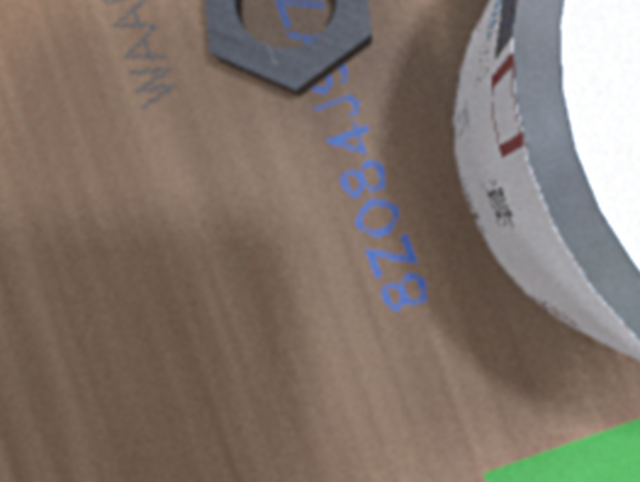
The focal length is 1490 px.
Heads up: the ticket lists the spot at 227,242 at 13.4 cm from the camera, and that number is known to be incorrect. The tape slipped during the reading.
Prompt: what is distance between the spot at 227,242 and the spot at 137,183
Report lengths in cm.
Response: 1.8 cm

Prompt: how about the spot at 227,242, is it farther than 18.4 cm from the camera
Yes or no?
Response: yes

